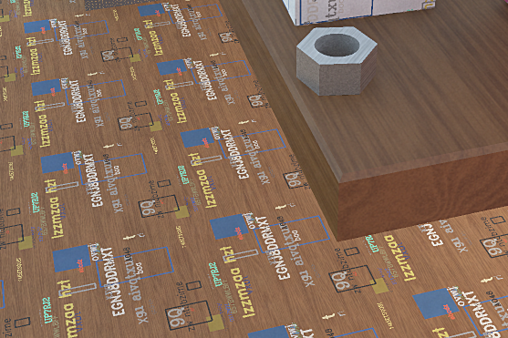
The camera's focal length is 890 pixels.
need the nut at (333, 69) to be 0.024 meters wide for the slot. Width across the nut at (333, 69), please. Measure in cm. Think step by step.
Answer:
Depth ≈ 32.7 cm
Opposite edges: (296, 61), (376, 61)
Span in the image = 376 − 296 = 80 px
Real span = depth × span in the image / focal length = 32.7 × 80 / 890 = 2.9 cm
